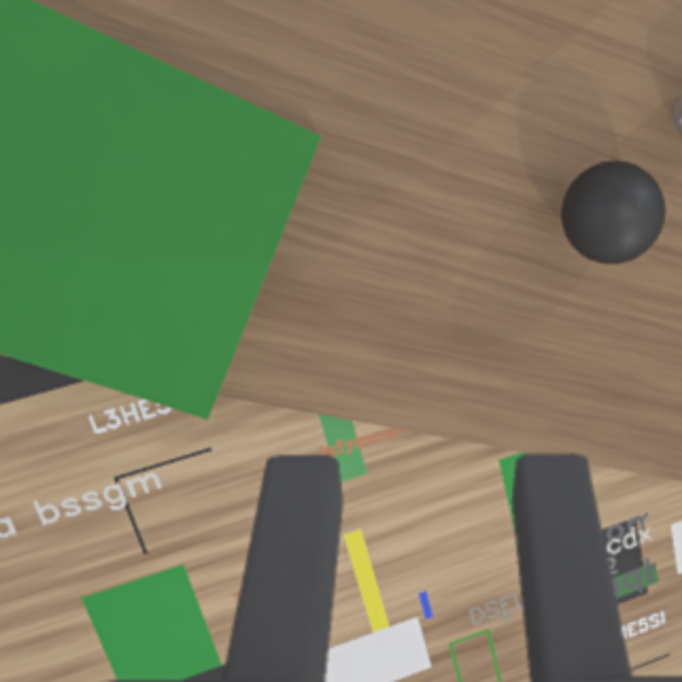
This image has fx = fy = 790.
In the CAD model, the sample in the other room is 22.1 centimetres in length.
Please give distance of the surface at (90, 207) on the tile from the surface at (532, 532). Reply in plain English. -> 20.5 centimetres or so.
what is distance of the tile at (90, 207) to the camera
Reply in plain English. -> About 26 centimetres from the camera.
